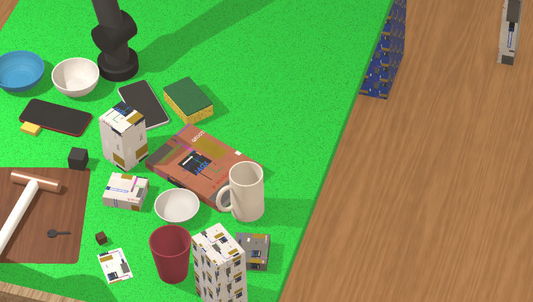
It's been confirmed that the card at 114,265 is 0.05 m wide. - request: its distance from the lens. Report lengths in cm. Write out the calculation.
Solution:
Actual size = 5.0 cm (as stated)
Edges: (103, 270), (126, 261)
Size in the image = √((126 - 103)² + (270 - 261)²) = 25 px
Focal length ≈ 1650 px
Depth = focal length · actual size / size in the image = 1650 · 5.0 / 25 = 330.0 cm
